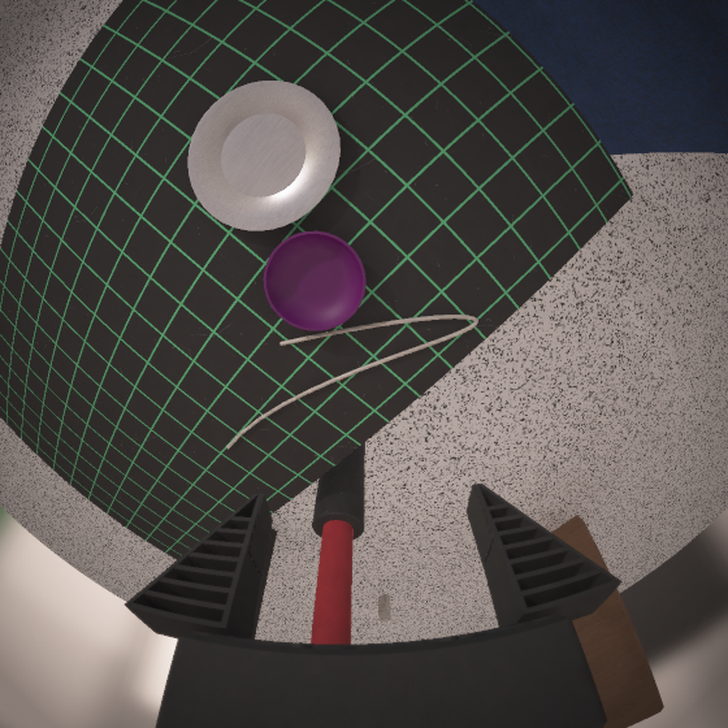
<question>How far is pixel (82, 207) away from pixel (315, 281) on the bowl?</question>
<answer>approximately 350 millimetres</answer>
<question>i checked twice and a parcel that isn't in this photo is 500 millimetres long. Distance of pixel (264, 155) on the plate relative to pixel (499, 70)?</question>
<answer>approximately 279 millimetres</answer>
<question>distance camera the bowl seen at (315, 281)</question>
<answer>approximately 379 millimetres</answer>
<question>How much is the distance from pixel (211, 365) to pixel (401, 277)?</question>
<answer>approximately 269 millimetres</answer>
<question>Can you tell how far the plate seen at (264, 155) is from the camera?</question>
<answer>approximately 315 millimetres</answer>
